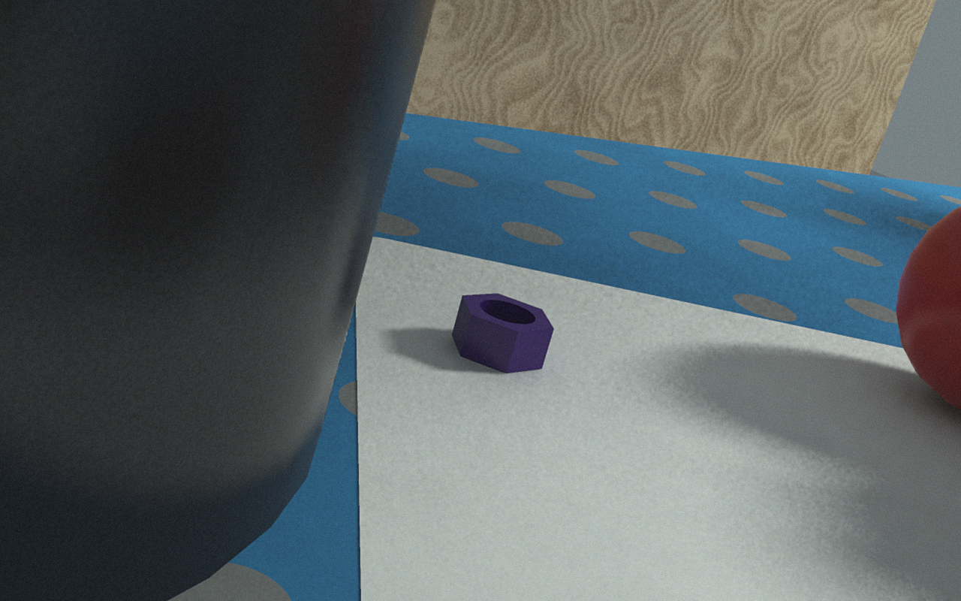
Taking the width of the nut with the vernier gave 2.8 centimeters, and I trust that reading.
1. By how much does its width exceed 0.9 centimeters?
1.9 centimeters
